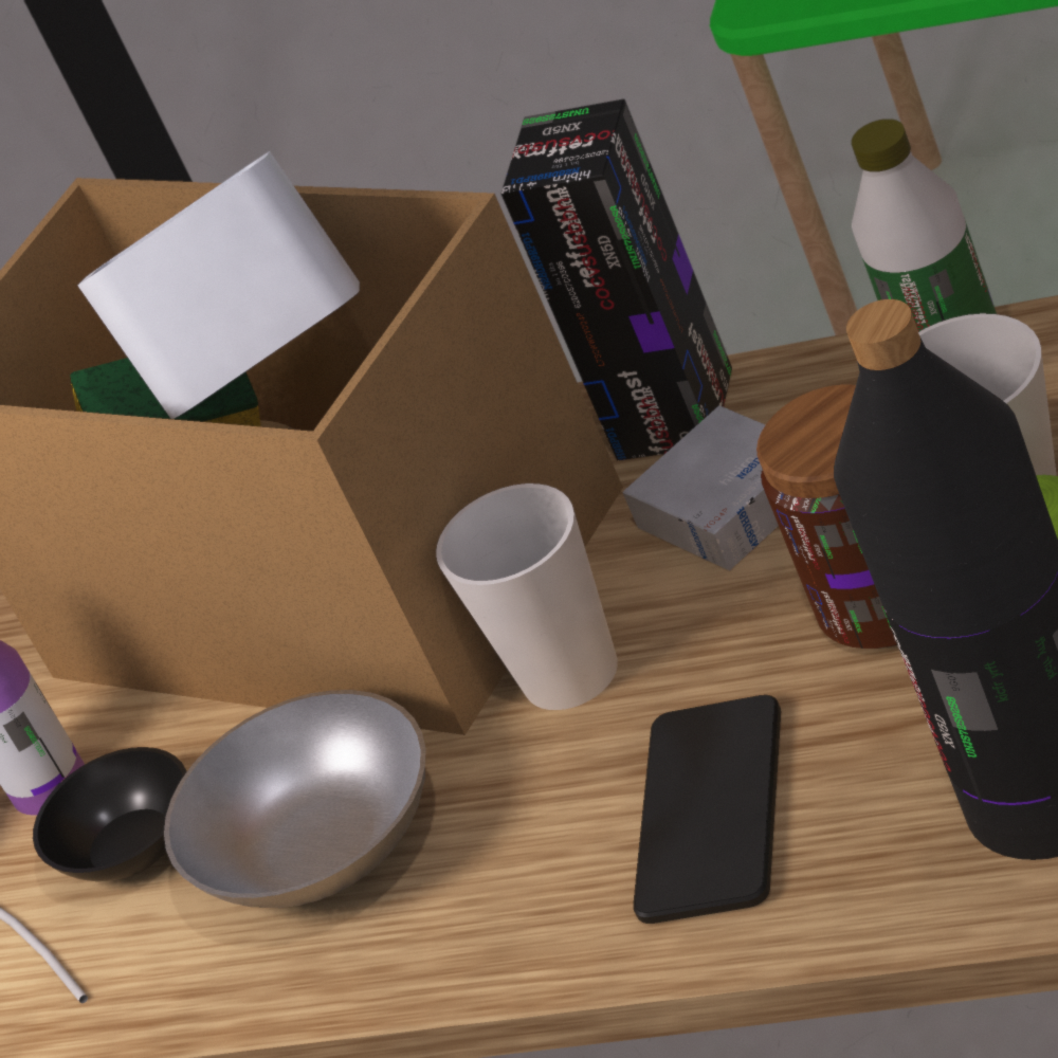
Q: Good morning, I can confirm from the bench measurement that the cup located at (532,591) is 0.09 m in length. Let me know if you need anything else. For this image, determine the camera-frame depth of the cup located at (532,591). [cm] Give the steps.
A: Real span = 9.0 cm (as stated)
Edge pixels: (492, 492), (556, 709)
Span in the image = √((556 - 492)² + (709 - 492)²) = 226 px
Focal length ≈ 3590 px
Distance = focal length × real span / span in the image = 3590 × 9.0 / 226 = 143.0 cm
